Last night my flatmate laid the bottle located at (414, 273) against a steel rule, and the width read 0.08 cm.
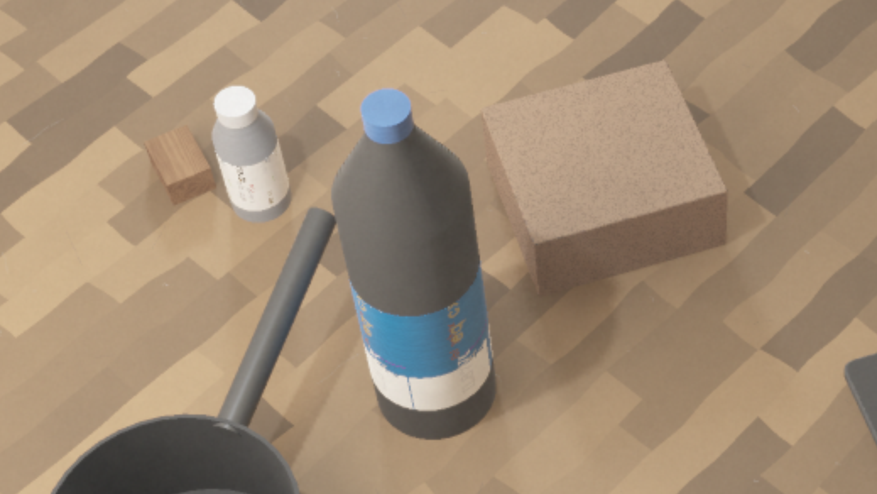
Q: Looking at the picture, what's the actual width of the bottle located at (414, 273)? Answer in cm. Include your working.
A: 0.08 cm can't be right, so I'll go by the picture.
Distance from the camera ~ 124.5 cm
Edges: (348, 276), (477, 251)
Size in the image = sqrt((477 - 348)**2 + (276 - 251)**2) = 131 px
Focal length ~ 1920 px
Real size = distance from the camera * size in the image / focal length = 124.5 * 131 / 1920 = 8.5 cm
